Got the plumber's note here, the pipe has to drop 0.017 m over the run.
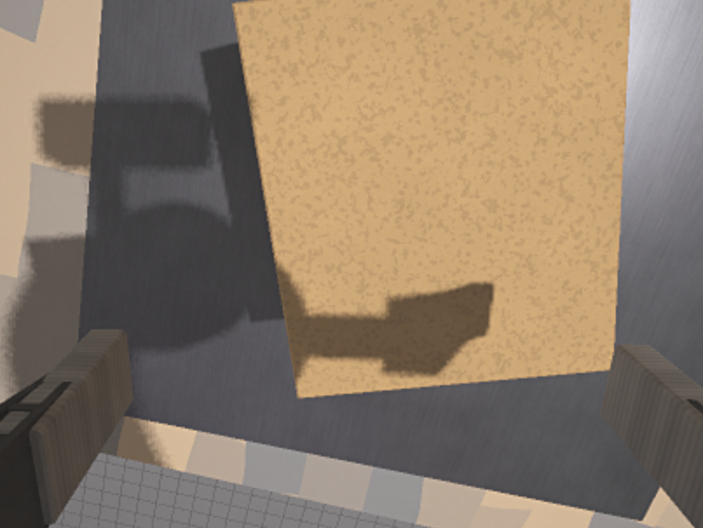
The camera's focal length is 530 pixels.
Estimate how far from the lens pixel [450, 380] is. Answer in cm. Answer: Approximately 18.1 cm
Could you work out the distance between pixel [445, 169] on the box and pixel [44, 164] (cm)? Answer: Approximately 19.7 cm
